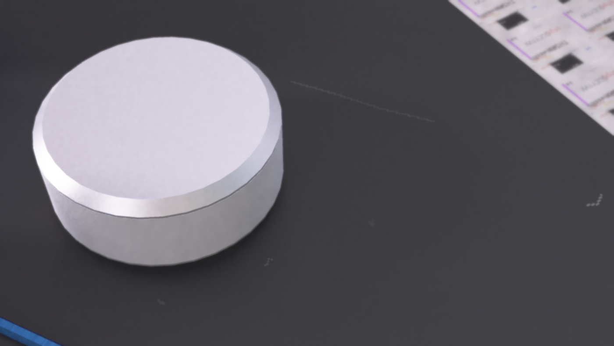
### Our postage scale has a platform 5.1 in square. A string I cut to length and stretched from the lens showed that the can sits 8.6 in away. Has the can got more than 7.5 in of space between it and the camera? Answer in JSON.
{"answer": true}

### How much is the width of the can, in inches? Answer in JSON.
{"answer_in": 2.5}

